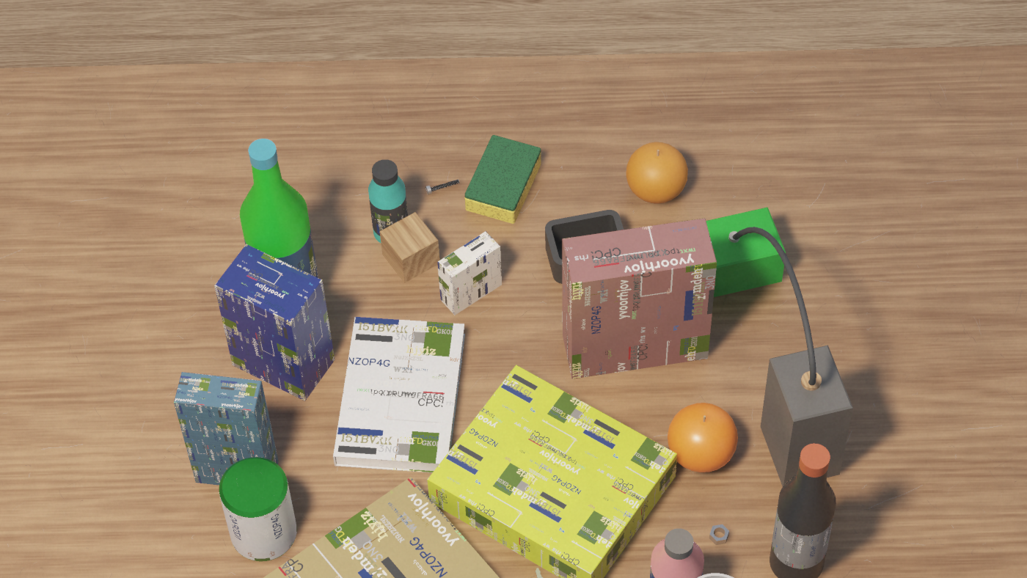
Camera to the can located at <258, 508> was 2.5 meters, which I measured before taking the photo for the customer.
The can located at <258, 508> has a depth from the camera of 2.5 meters.
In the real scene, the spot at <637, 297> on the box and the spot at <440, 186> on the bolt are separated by 0.38 meters, point to point.
